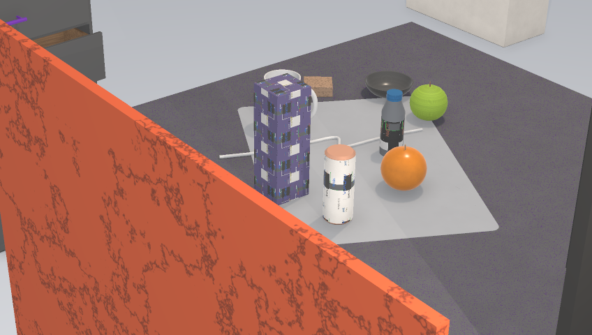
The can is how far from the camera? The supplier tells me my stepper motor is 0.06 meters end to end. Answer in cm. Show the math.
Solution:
Physical size ≈ 14.0 cm
Edge pixels: (337, 224), (340, 144)
Size in the image = √((340 − 337)² + (224 − 144)²) = 80 px
Focal length ≈ 1090 px
Distance from the camera = focal length × physical size / size in the image = 1090 × 14.0 / 80 = 190.8 cm
